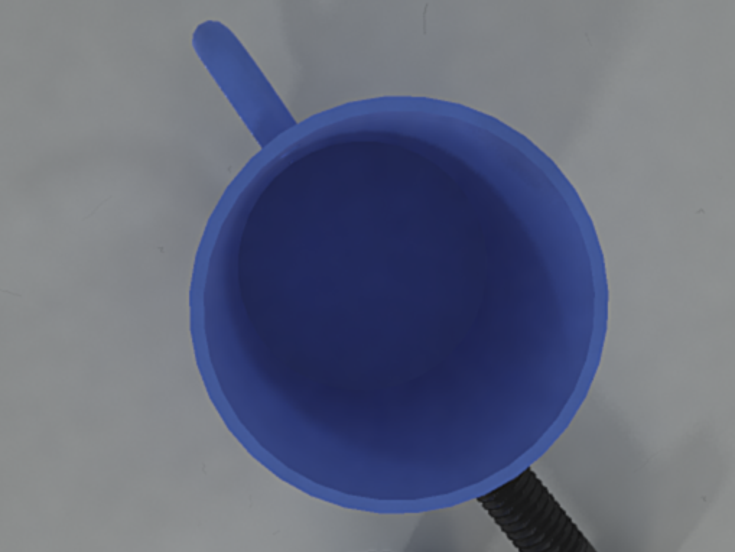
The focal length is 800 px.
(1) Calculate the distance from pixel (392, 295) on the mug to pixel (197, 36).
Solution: The 3D distance between pixel (392, 295) on the mug and pixel (197, 36) comes to 11.3 centimetres.
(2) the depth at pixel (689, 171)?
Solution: Measured from the camera, pixel (689, 171) is 27.4 centimetres away.
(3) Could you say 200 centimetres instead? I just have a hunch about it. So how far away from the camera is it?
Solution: The depth of pixel (689, 171) is 27.4 centimetres.
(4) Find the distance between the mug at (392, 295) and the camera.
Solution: The distance between the lens and the mug at (392, 295) is 26.5 centimetres.
